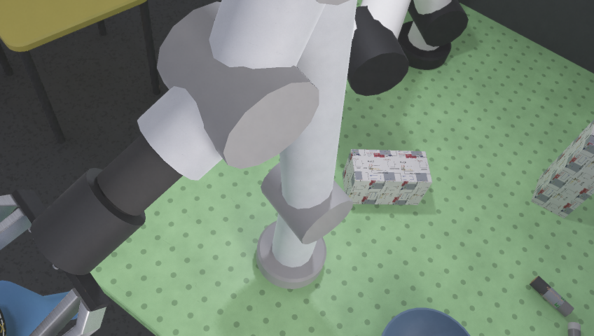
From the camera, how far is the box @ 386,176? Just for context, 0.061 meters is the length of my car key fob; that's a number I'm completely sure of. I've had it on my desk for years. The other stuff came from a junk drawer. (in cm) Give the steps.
Real size ≈ 14.8 cm
Opposite edges: (342, 176), (431, 177)
Size in the image = sqrt((431 - 342)^2 + (177 - 176)^2) = 89 px
Focal length ≈ 520 px
Distance = focal length * real size / size in the image = 520 * 14.8 / 89 = 86.5 cm
